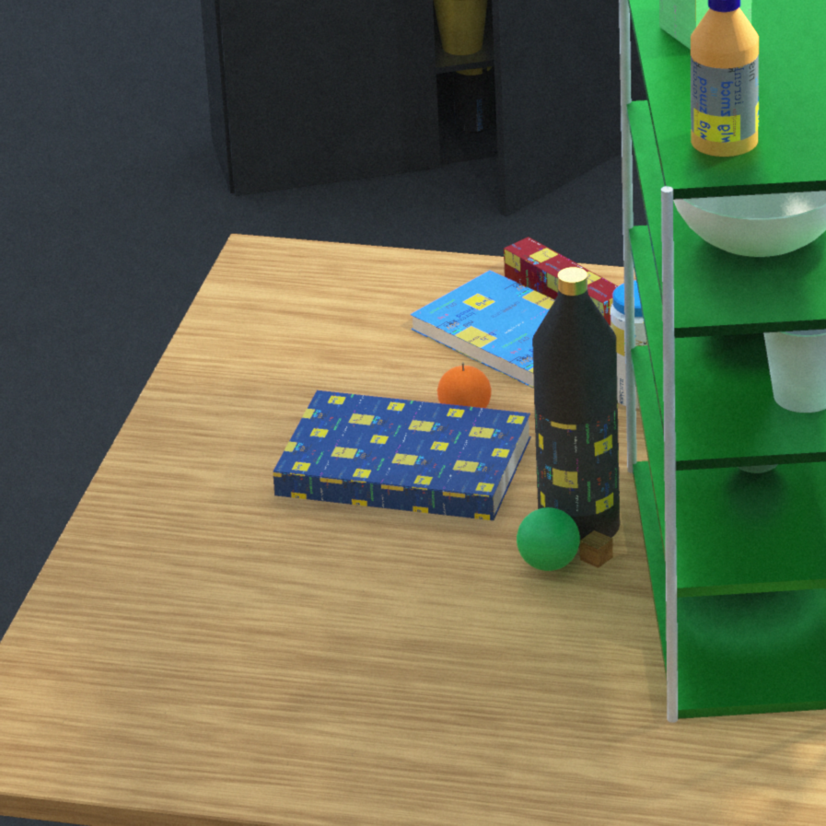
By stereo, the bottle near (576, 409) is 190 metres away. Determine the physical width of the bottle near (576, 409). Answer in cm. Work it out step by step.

190 metres can't be right, so I'll go by the picture.
Distance from the camera: about 397.5 cm
Edges: (534, 404), (617, 402)
Size in pixels = sqrt((617 - 534)^2 + (404 - 402)^2) = 83 px
Focal length: about 3800 px
Real size = distance from the camera * size in pixels / focal length = 397.5 * 83 / 3800 = 8.7 cm
